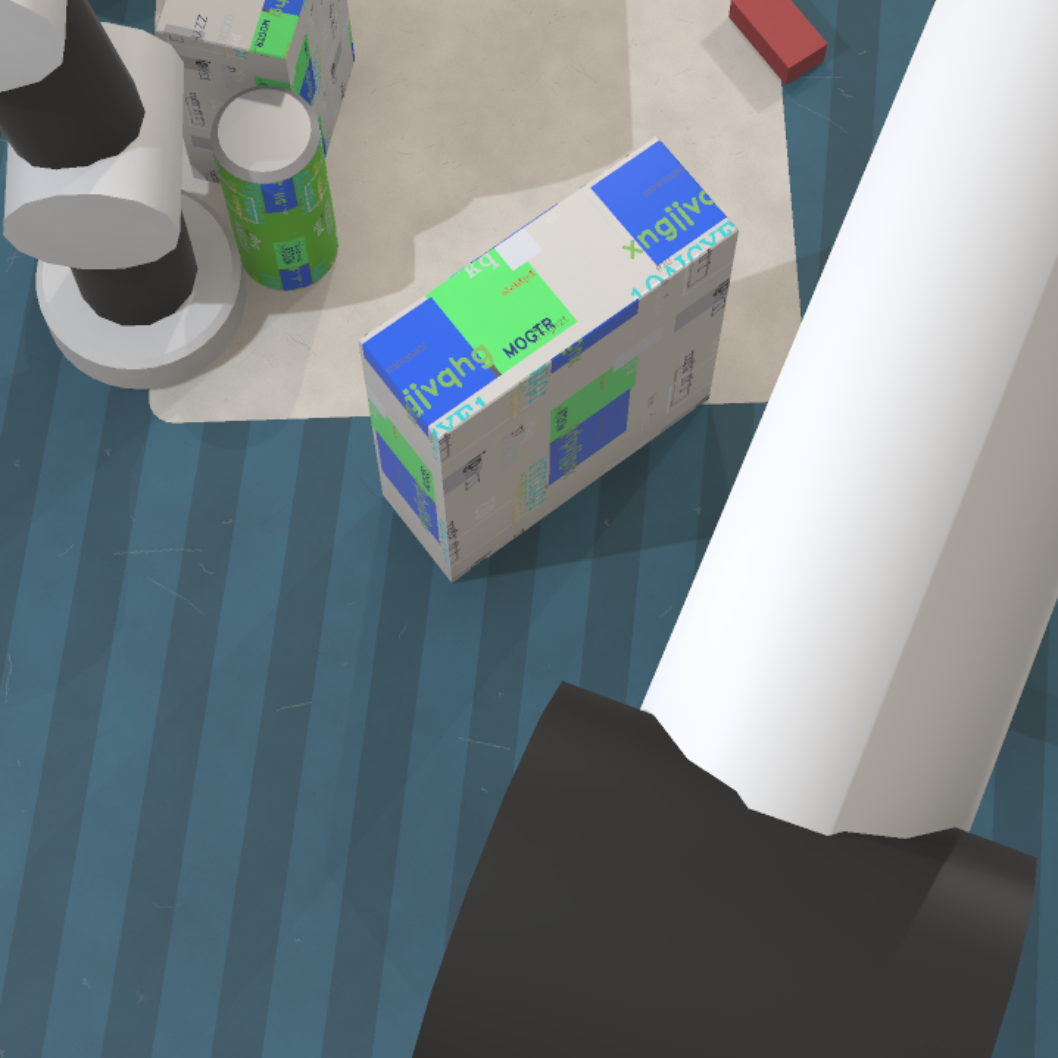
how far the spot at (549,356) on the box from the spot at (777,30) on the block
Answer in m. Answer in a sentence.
Taking depth into account, the spot at (549,356) on the box and the spot at (777,30) on the block are 0.349m apart.
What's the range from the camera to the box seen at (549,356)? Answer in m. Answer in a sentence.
Measured from the camera, the box seen at (549,356) is 1.111m away.
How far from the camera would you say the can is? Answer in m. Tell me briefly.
In camera coordinates, the can has a depth of 1.228m.
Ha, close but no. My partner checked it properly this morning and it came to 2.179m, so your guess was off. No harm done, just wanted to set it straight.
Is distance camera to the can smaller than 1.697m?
Nope
